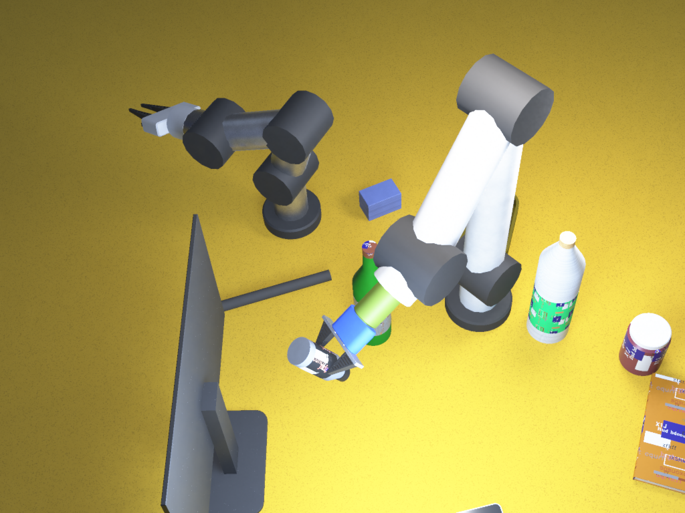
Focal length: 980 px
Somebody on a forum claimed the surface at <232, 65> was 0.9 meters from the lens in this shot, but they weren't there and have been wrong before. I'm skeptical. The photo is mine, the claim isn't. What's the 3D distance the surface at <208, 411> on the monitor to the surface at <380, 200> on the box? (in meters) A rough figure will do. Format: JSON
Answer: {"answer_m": 0.7}
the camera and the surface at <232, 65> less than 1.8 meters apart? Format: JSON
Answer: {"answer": false}
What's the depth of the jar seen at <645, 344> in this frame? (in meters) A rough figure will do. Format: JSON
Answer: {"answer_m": 1.9}
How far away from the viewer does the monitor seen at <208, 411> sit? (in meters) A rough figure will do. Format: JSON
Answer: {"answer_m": 1.7}
